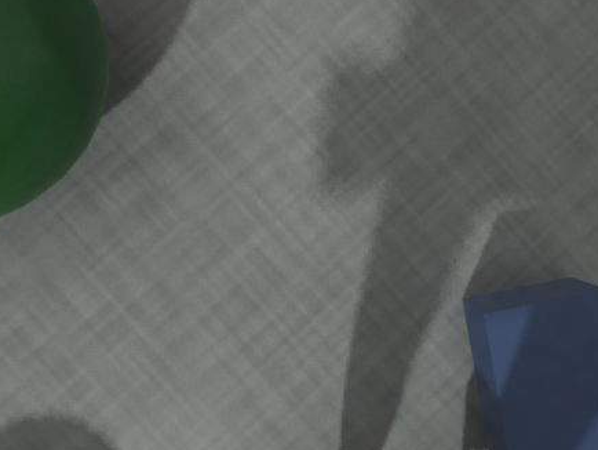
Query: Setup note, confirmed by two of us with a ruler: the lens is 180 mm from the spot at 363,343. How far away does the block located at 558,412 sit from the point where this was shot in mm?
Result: 155 mm
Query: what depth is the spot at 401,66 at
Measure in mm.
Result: 176 mm
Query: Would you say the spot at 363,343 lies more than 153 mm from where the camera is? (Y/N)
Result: Y
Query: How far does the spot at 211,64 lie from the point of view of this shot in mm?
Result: 178 mm
